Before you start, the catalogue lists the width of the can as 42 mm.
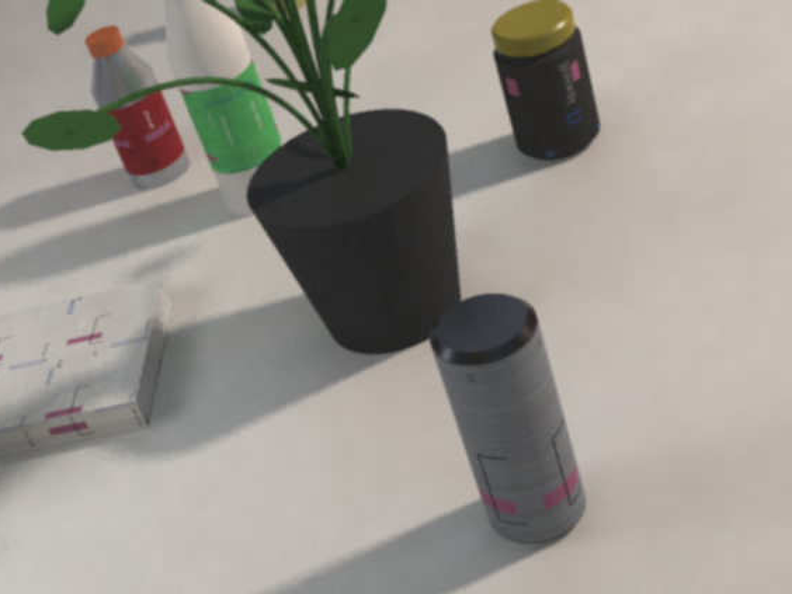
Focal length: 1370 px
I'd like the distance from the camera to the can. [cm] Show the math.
Real size ≈ 4.2 cm, as given
Opposite edges: (461, 434), (560, 402)
Size in the image = √((560 − 461)² + (434 − 402)²) = 104 px
Depth = focal length × real size / size in the image = 1370 × 4.2 / 104 = 55.3 cm
